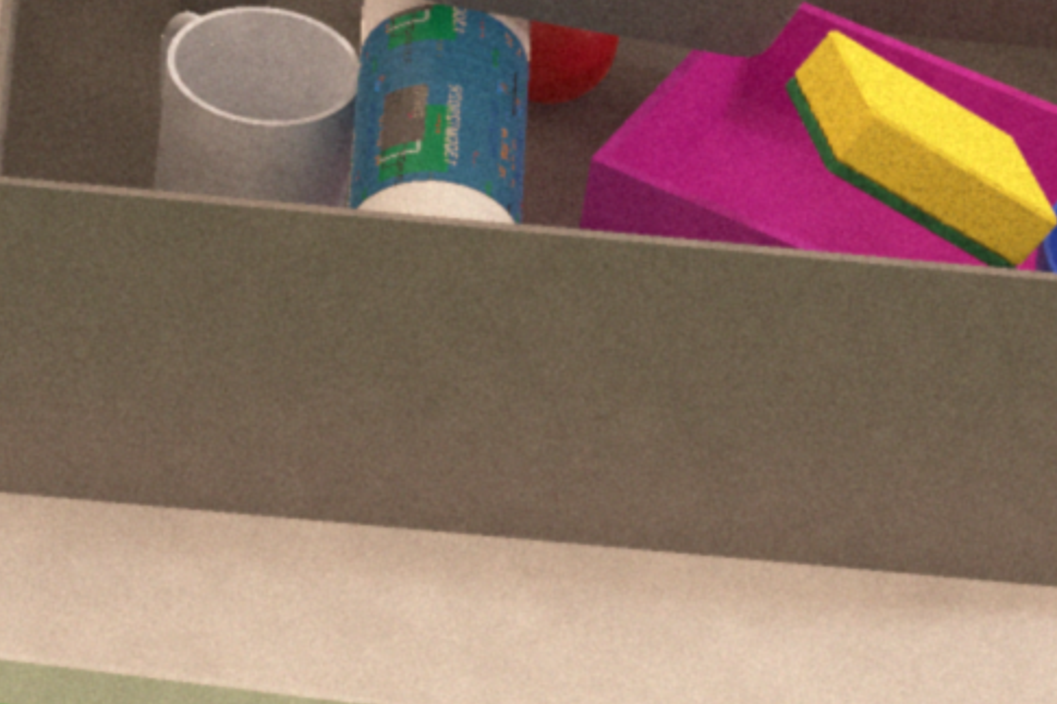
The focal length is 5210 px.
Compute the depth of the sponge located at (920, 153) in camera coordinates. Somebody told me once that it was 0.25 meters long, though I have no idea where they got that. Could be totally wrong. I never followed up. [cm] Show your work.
Physical size: about 12.8 cm
Edges: (795, 78), (1048, 232)
Size in pixels = sqrt((1048 - 795)^2 + (232 - 78)^2) = 296 px
Distance = focal length * physical size / size in pixels = 5210 * 12.8 / 296 = 225.3 cm
